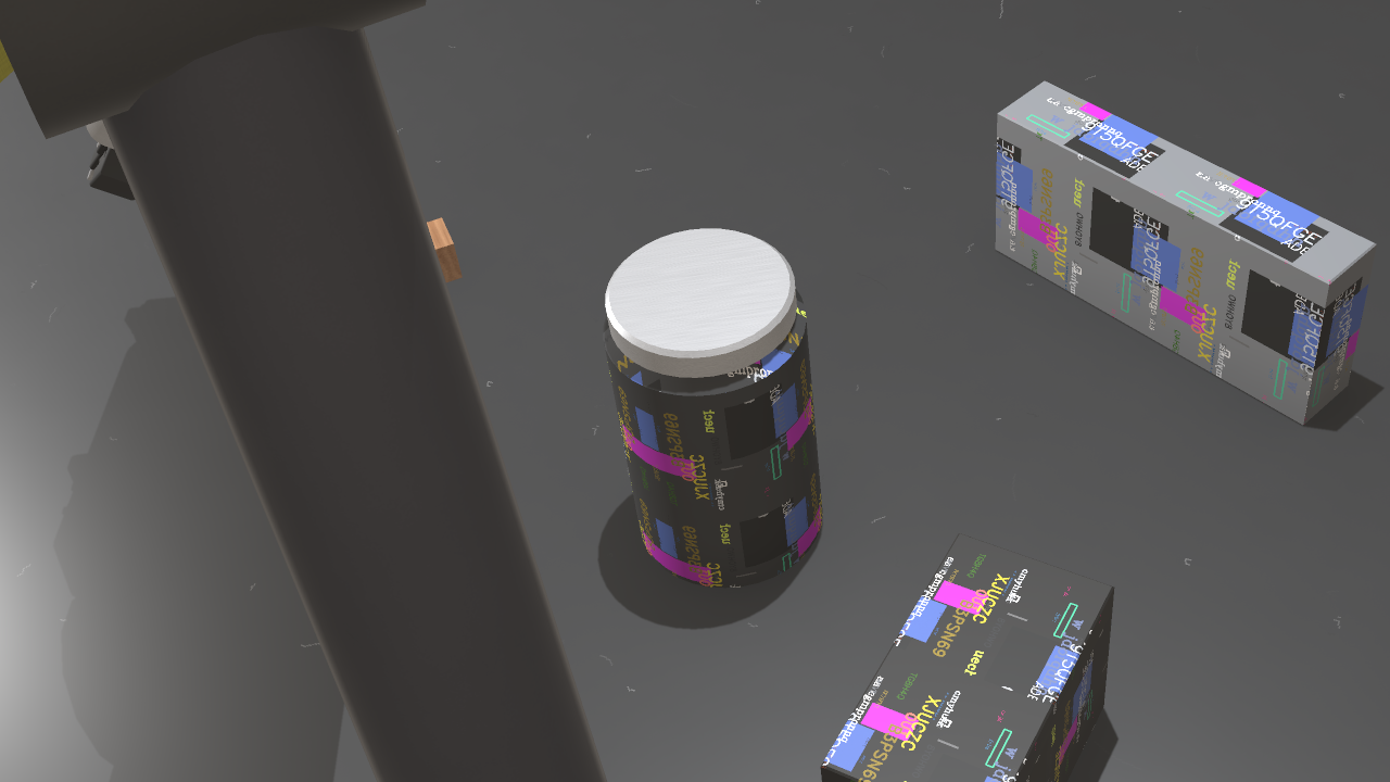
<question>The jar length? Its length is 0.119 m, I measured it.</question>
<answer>0.119 m.</answer>
